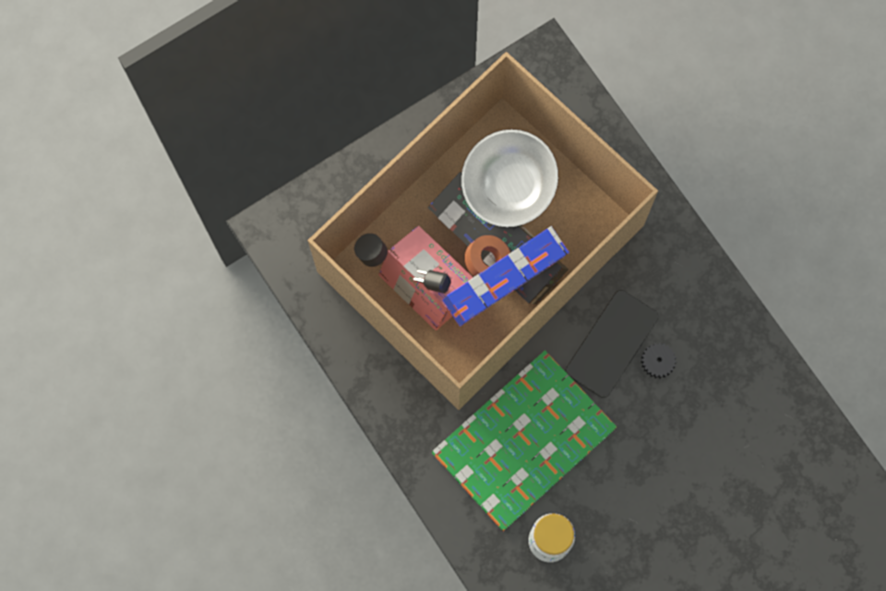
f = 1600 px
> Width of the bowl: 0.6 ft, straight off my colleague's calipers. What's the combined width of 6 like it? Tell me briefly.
That would be 3.6 ft.
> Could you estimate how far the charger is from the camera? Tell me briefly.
Along the camera's viewing axis, the charger is 9.9 ft out.
